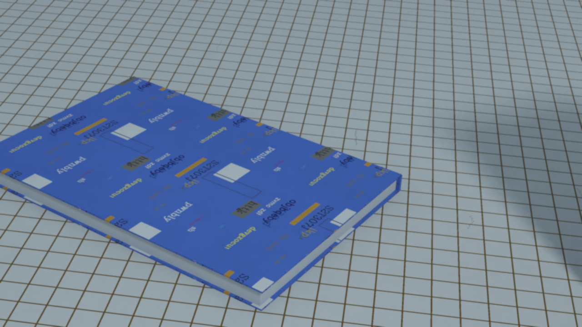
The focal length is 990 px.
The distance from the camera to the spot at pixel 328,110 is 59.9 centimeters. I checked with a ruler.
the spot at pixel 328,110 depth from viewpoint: 59.9 centimeters
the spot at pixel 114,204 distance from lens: 47.8 centimeters
